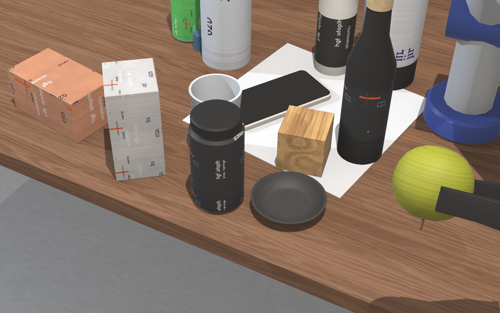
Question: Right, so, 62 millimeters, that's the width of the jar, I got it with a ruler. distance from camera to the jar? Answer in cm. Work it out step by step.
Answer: Actual span = 6.2 cm (your figure)
Opposite edges: (190, 155), (244, 155)
Span in pixels = 244 − 190 = 54 px
Focal length ≈ 730 px
Depth = focal length × actual span / span in pixels = 730 × 6.2 / 54 = 83.8 cm
